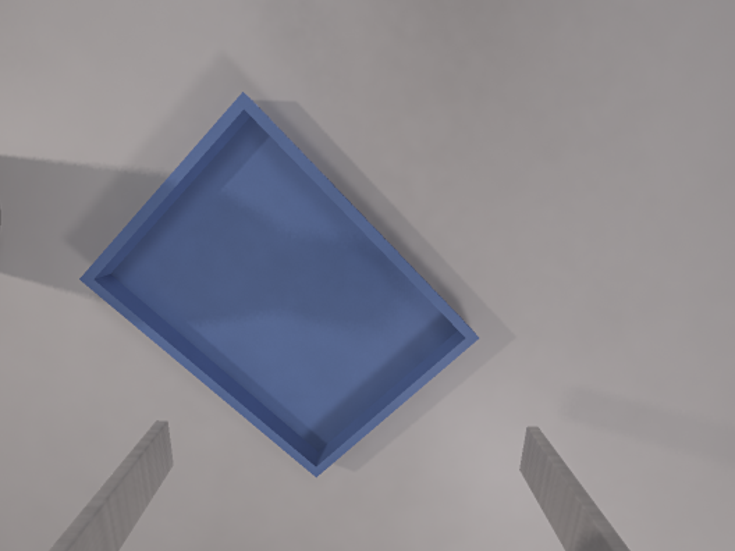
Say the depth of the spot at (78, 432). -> Its depth is about 23 centimetres.
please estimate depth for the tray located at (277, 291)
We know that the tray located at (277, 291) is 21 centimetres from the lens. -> I'll go with the given 21 centimetres.
